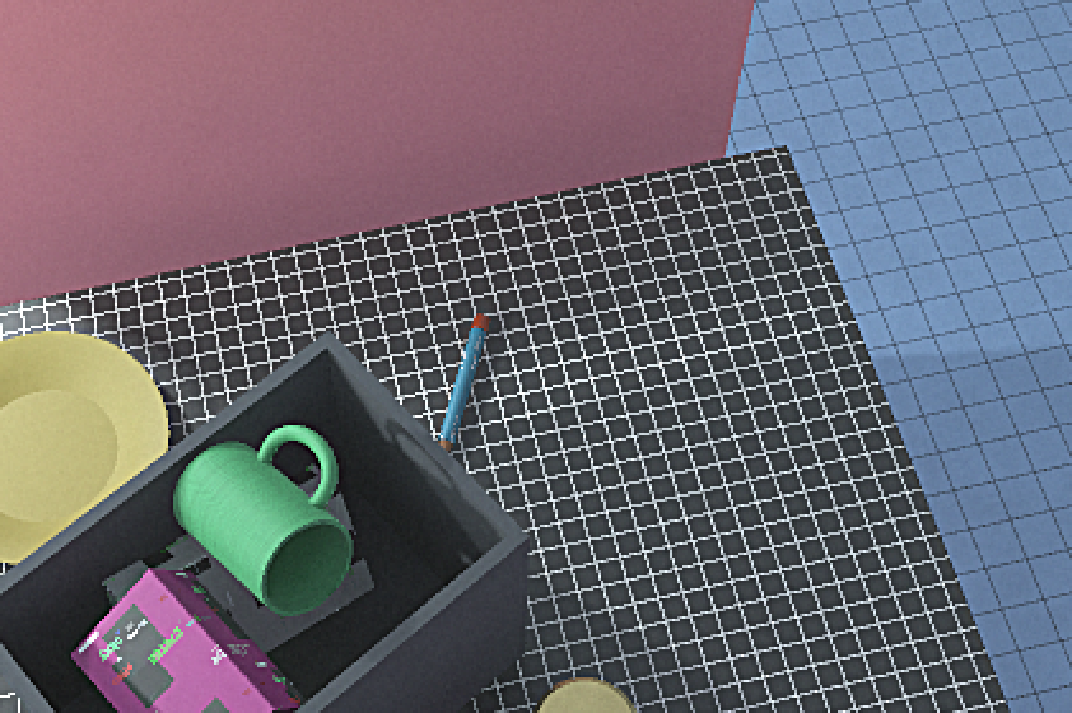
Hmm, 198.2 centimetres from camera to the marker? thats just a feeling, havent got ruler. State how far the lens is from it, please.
143.6 centimetres
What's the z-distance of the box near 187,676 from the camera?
112.1 centimetres
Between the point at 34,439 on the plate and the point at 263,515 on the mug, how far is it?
36.6 centimetres
